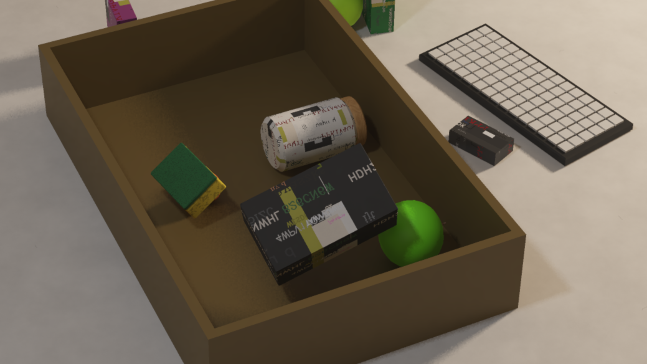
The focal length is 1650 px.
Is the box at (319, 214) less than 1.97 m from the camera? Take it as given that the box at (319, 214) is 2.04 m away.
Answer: no
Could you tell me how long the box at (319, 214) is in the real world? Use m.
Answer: 0.17 m
